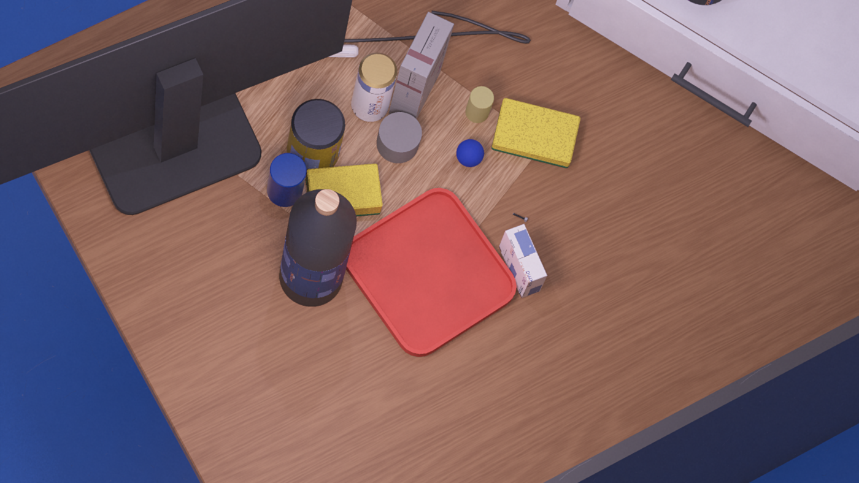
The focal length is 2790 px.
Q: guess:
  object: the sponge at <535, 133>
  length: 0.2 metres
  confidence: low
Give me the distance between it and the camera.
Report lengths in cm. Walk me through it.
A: True size ≈ 11.2 cm
Edge pixels: (497, 123), (574, 142)
Size in the image = √((574 − 497)² + (142 − 123)²) = 79 px
Distance from the camera = focal length × true size / size in the image = 2790 × 11.2 / 79 = 395.5 cm
